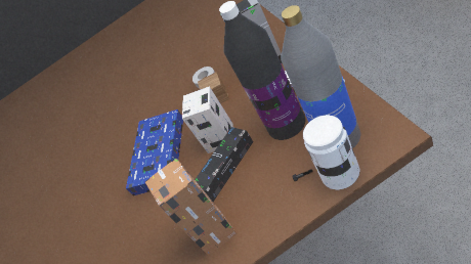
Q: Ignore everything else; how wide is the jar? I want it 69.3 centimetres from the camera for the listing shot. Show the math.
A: Depth ~ 83.7 cm
Edge pixels: (312, 161), (350, 143)
Size in pixels = sqrt((350 - 312)**2 + (161 - 143)**2) = 42 px
Focal length ~ 480 px
Actual size = depth * size in pixels / focal length = 83.7 * 42 / 480 = 7.3 cm
